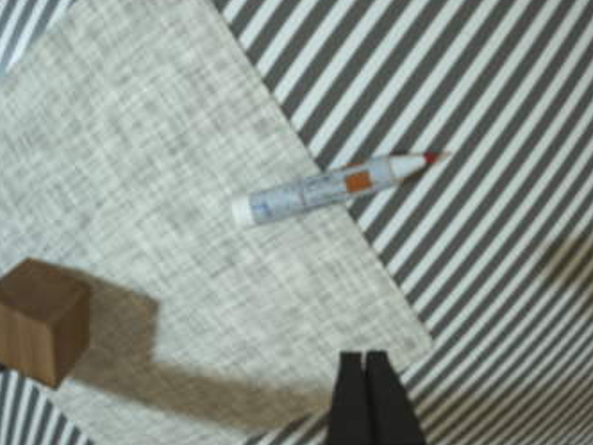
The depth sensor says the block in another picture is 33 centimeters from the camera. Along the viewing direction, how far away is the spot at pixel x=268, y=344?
Roughly 26 centimeters.
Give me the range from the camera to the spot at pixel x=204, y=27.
Roughly 20 centimeters.
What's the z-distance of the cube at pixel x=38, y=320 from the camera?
Roughly 21 centimeters.
